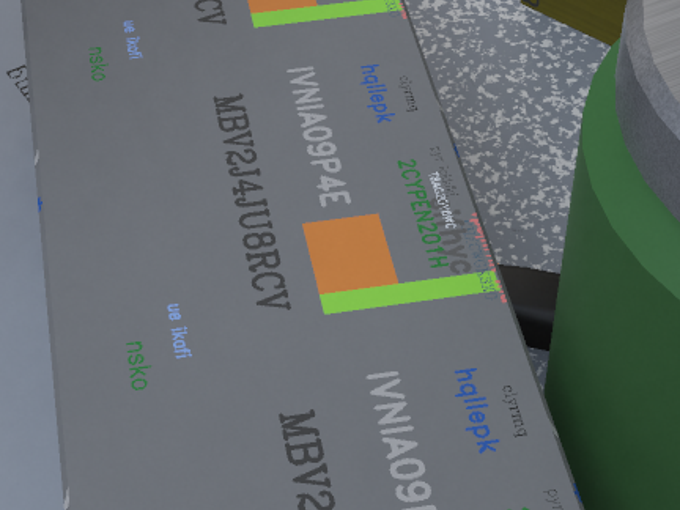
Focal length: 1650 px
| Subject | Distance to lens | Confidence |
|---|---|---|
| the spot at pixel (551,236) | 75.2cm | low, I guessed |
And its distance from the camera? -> approximately 34.8cm
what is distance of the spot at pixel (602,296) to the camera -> approximately 22cm
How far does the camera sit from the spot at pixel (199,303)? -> approximately 23.8cm
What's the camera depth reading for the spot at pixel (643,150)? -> approximately 20.5cm
